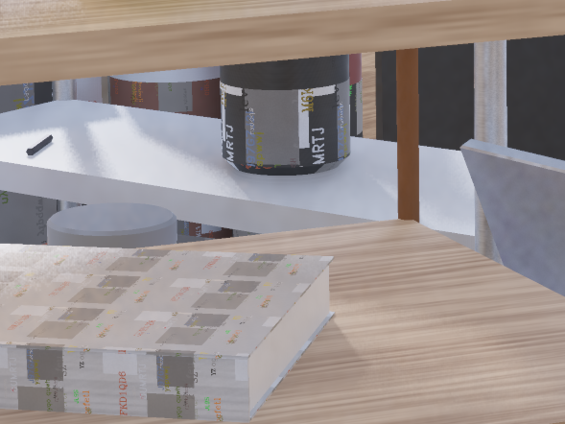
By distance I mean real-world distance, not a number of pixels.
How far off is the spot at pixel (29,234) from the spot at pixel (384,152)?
Around 0.34 m.

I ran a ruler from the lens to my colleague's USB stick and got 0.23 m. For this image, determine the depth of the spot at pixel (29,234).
Around 1.74 m.

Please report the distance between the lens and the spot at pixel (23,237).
Around 1.73 m.

